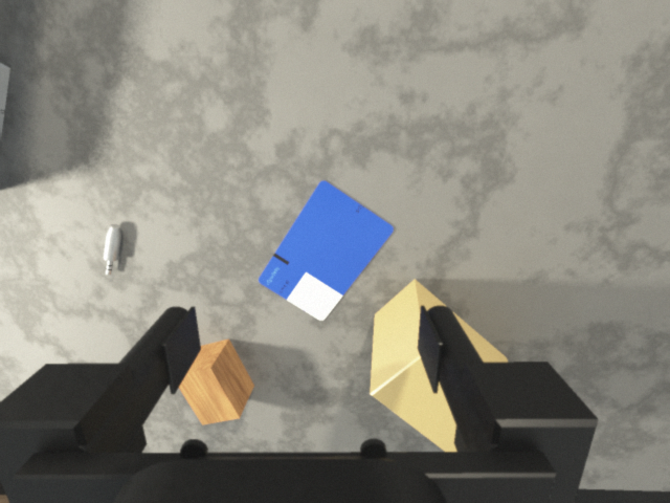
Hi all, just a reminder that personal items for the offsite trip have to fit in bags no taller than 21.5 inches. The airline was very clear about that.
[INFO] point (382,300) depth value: 9.9 inches
